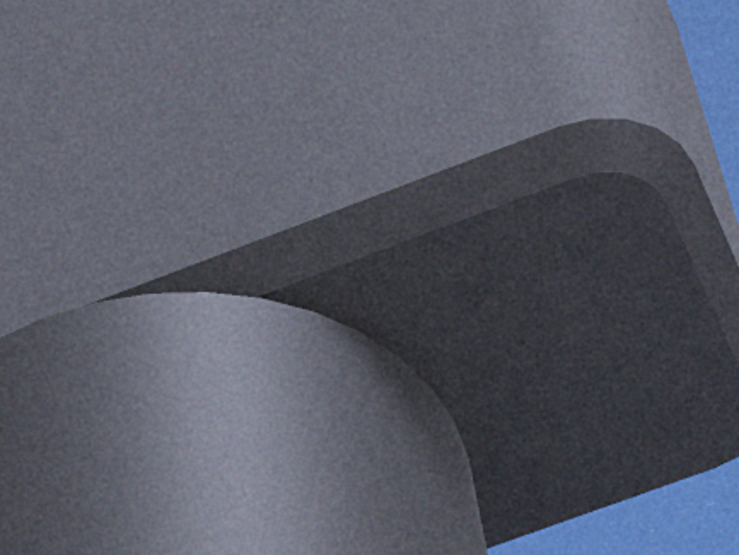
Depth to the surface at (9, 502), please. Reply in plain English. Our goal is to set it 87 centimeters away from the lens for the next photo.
I'd say 29.1 centimeters.
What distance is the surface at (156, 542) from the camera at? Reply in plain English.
That's 28.2 centimeters.
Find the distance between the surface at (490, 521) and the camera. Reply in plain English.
33.2 centimeters from the camera.
